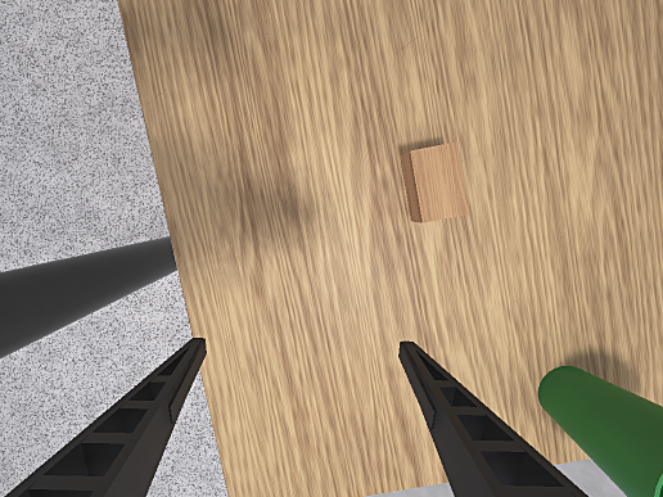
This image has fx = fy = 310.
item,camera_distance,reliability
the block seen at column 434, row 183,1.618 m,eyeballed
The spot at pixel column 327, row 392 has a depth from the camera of 0.299 m.
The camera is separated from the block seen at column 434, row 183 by 0.254 m.
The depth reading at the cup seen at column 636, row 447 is 0.229 m.
